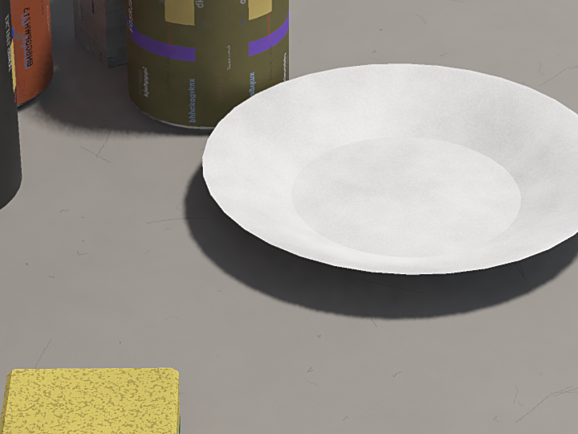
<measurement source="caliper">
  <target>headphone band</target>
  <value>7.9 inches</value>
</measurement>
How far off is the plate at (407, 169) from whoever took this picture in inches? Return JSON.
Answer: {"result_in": 39.7}
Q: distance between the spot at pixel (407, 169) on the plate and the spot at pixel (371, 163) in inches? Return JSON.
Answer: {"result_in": 0.6}
